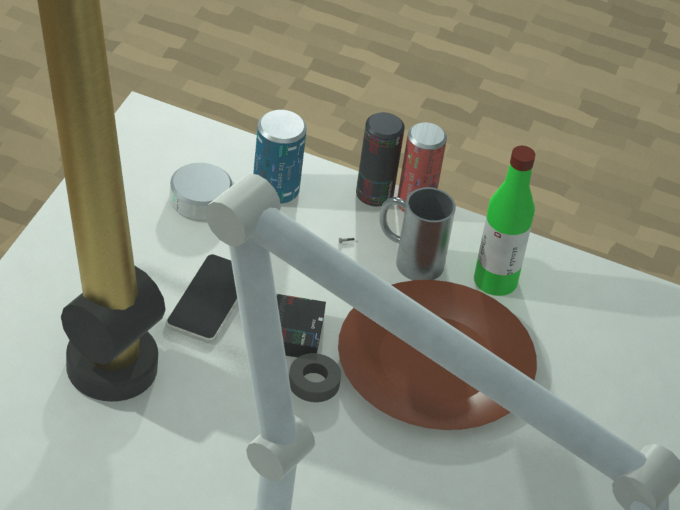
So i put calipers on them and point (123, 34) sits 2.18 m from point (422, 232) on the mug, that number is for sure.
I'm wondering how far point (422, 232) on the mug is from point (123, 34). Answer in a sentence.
Point (422, 232) on the mug and point (123, 34) are 2.18 m apart.

